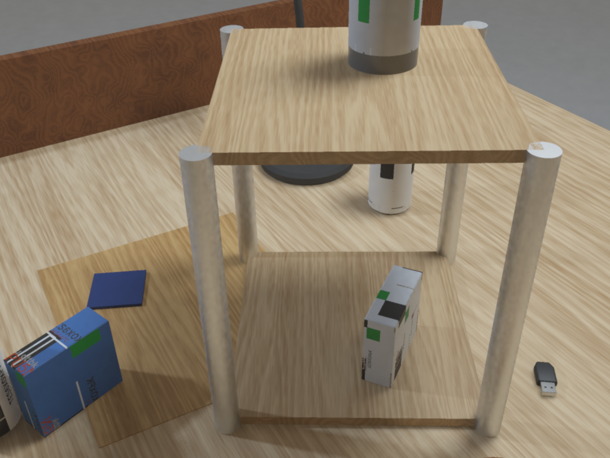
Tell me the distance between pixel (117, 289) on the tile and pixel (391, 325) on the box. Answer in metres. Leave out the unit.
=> 0.317
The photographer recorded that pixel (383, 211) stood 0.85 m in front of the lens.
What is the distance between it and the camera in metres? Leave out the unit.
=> 0.85
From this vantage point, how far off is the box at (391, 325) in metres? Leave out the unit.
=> 0.573
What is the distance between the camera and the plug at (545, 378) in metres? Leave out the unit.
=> 0.625
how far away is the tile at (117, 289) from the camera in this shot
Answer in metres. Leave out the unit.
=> 0.738
